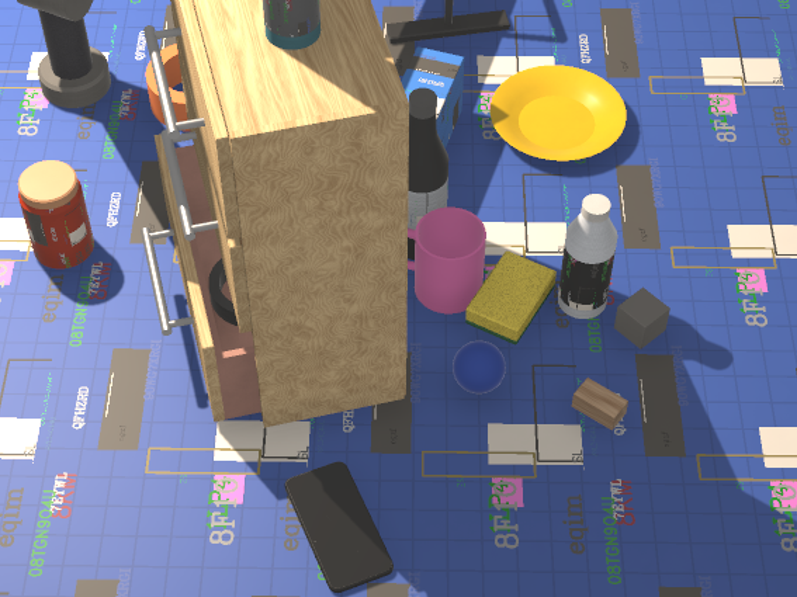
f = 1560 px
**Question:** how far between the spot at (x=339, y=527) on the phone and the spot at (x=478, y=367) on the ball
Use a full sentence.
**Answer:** Between the spot at (x=339, y=527) on the phone and the spot at (x=478, y=367) on the ball, the distance is 0.23 m.

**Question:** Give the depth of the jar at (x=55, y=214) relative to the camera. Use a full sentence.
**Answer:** Measured from the camera, the jar at (x=55, y=214) is 1.73 m away.

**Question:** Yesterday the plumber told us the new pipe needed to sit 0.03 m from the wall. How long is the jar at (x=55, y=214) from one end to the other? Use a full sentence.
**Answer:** The overall length of the jar at (x=55, y=214) works out to 0.13 m.

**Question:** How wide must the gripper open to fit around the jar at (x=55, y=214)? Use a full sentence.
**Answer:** The width across the jar at (x=55, y=214) works out to 0.07 m.

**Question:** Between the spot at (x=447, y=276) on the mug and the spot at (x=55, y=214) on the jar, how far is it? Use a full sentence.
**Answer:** The segment joining the spot at (x=55, y=214) on the jar and the spot at (x=447, y=276) on the mug has a length of 0.44 m.

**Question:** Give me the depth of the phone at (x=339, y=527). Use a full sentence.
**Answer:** The range from the camera to the phone at (x=339, y=527) is 1.58 m.

